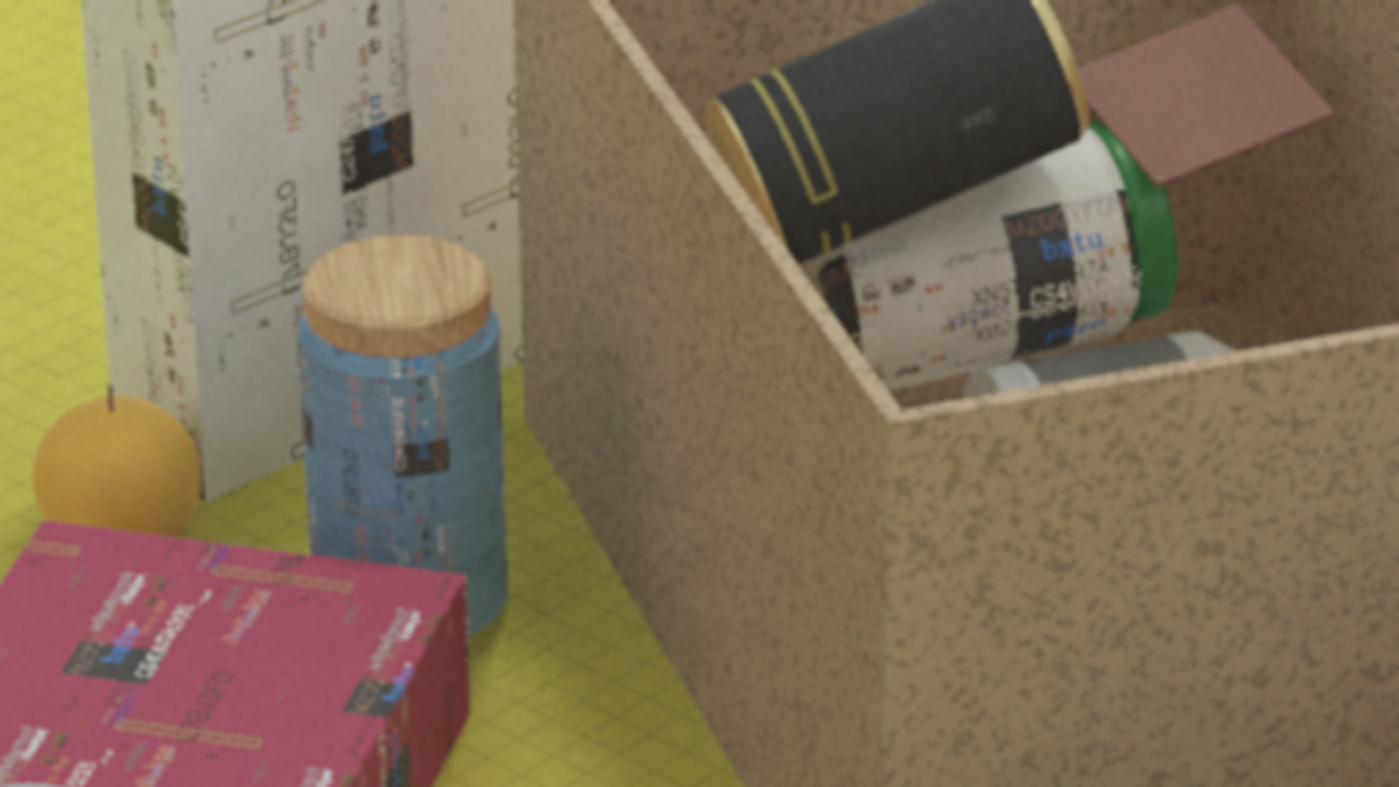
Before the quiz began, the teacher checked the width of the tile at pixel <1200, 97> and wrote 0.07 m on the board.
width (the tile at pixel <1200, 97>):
0.07 m
